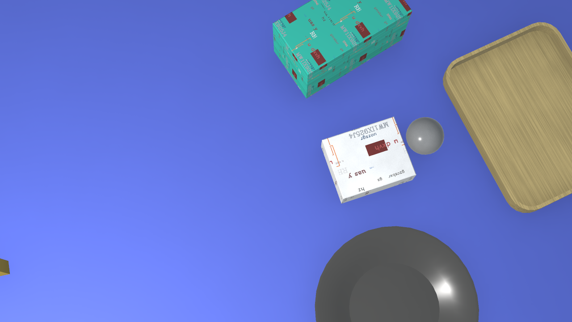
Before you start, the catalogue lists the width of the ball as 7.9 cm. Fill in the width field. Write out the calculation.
Real size = 7.9 cm (as stated)
There's nothing to calculate: the width is 7.9 cm.
